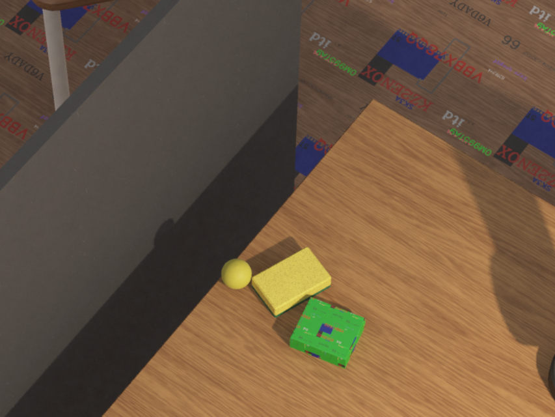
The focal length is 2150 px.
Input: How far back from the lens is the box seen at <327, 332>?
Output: 2.97 metres
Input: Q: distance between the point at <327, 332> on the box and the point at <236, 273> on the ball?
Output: 0.15 metres
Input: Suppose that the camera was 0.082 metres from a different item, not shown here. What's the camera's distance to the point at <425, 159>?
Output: 3.16 metres
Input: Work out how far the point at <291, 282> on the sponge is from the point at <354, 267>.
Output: 0.1 metres
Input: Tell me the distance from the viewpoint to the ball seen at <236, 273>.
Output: 3.01 metres
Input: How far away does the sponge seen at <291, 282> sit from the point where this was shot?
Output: 3.02 metres
